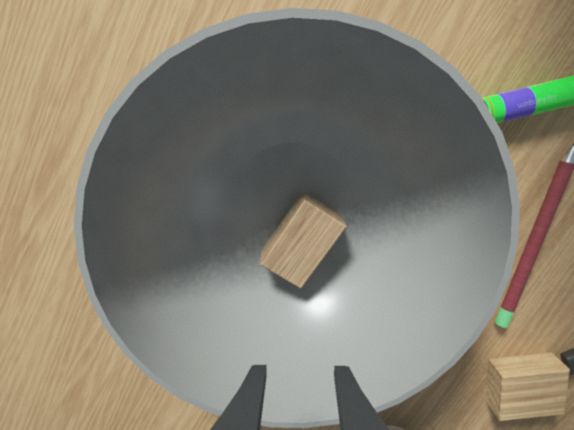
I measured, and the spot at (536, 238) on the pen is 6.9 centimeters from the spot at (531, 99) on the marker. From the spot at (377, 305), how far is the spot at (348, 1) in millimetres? 135 mm
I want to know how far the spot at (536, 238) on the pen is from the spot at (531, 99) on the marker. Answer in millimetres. 69 mm
